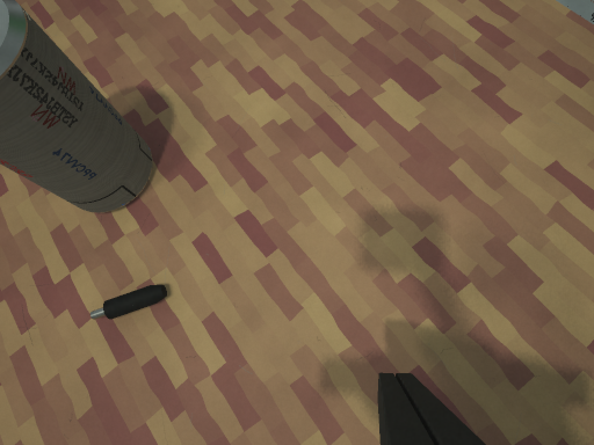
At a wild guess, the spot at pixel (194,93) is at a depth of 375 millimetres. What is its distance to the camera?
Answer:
About 285 millimetres.
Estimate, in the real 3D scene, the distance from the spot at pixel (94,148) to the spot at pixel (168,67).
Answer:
About 124 millimetres.
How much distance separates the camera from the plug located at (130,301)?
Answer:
About 222 millimetres.
